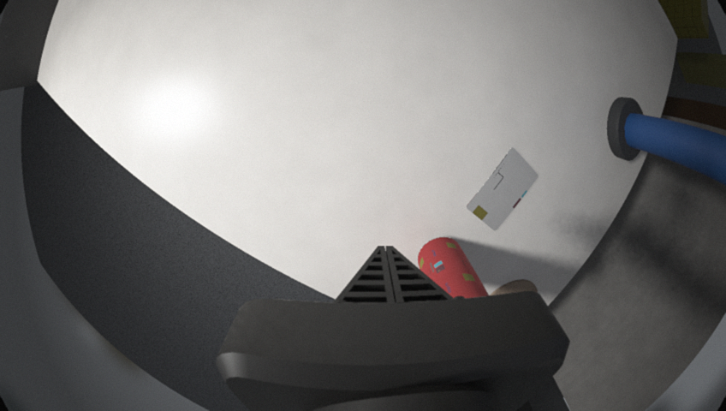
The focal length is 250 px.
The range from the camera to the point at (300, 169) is 25.3 centimetres.
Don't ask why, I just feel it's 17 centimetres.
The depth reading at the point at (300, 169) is 25.3 centimetres.
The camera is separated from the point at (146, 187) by 122.1 centimetres.
